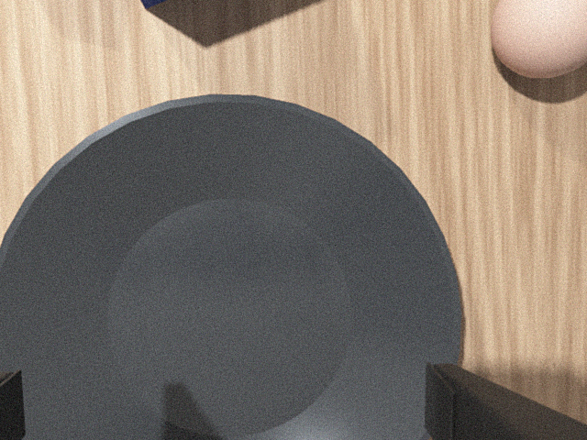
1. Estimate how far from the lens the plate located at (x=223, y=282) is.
Approx. 20.6 cm
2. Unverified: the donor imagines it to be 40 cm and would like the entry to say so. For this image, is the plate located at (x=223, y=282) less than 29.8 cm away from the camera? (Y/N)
Y
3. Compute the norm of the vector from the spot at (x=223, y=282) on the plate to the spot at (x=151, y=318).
Approx. 3.4 cm
